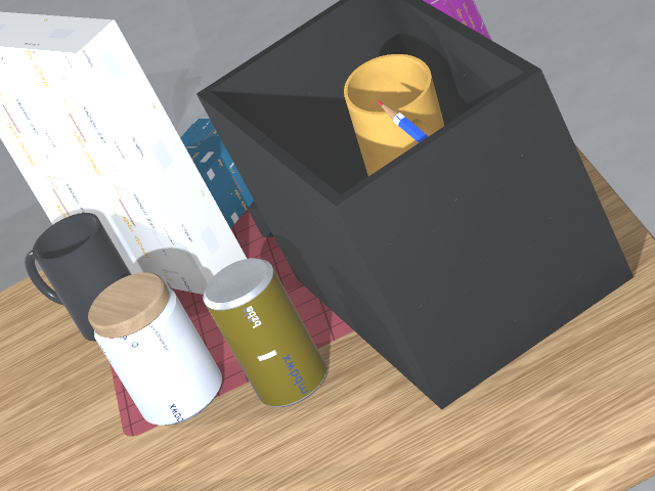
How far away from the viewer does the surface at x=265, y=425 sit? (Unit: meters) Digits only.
2.02
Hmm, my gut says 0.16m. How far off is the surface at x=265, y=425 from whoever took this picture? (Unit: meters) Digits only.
2.02
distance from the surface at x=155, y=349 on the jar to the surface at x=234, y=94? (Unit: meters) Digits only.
0.24
